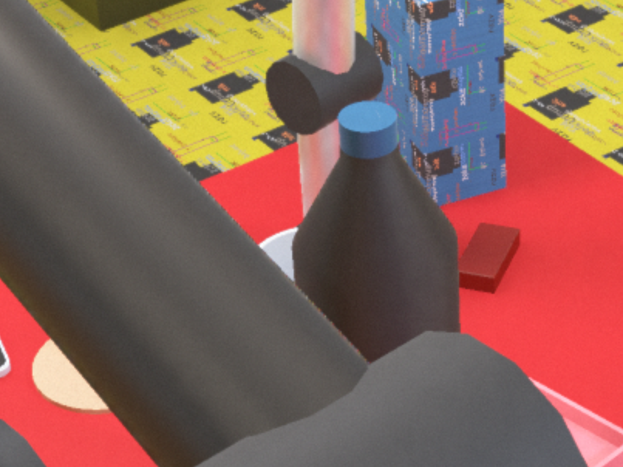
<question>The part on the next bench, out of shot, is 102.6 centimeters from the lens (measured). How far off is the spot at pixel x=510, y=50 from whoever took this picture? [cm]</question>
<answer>358.9 centimeters</answer>
